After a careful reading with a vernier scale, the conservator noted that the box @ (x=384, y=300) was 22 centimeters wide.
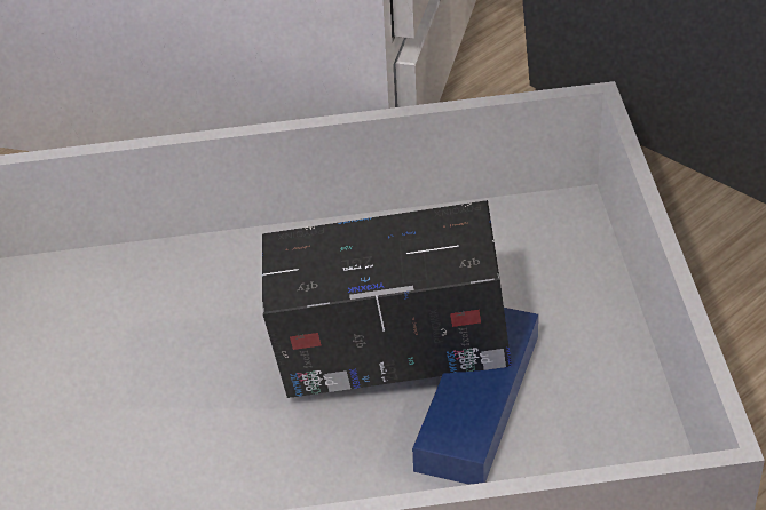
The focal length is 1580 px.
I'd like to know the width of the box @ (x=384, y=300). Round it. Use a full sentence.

Width-wise, the box @ (x=384, y=300) comes in at 22 centimeters.

